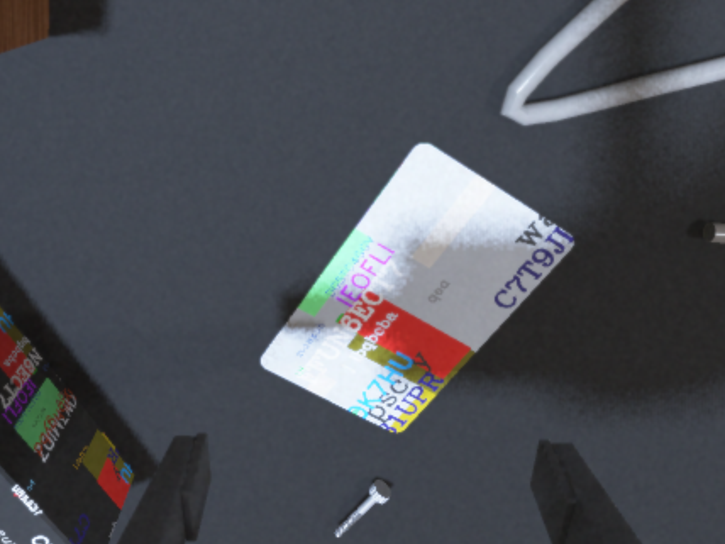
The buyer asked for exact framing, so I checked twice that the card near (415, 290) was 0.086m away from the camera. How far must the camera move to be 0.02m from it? 0.066m
